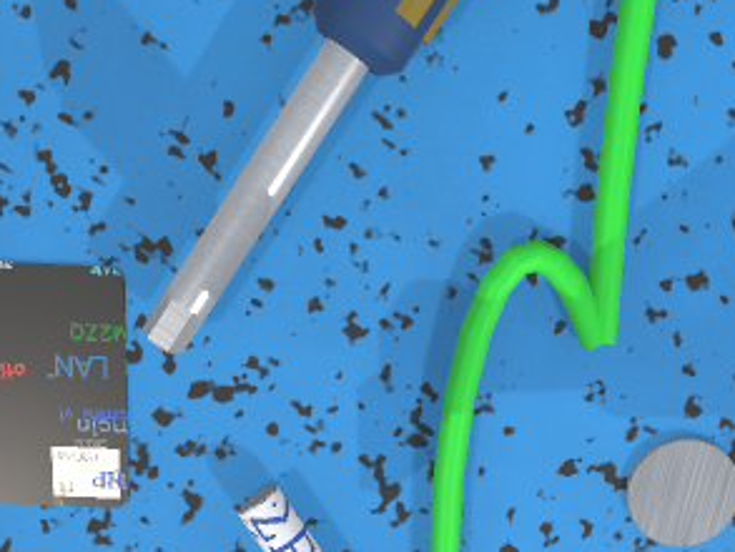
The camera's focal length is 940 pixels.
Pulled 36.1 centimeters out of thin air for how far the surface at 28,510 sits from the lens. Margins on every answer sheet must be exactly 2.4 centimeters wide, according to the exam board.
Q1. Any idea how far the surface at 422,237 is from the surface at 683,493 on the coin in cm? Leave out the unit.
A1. 8.1

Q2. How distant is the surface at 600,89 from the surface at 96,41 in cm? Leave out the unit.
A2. 10.2

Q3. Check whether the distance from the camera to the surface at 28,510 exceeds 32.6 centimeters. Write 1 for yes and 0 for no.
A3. 0

